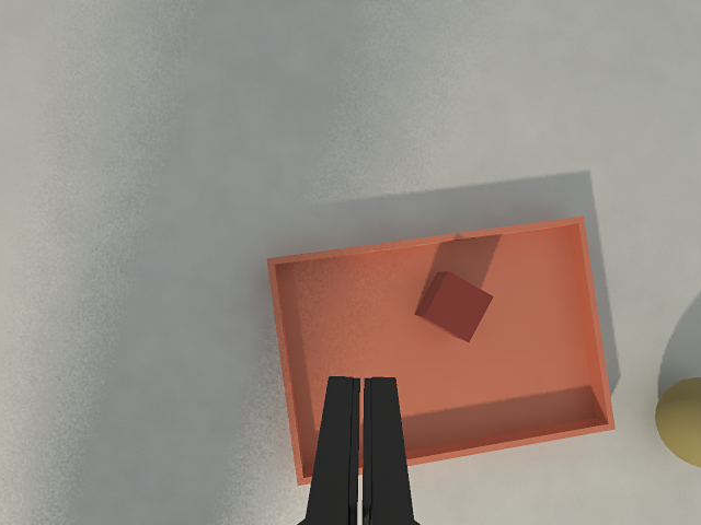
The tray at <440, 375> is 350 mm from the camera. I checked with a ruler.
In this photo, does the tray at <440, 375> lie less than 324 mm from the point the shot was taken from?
no
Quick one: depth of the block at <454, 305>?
321 mm
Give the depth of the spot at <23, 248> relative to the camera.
341 mm
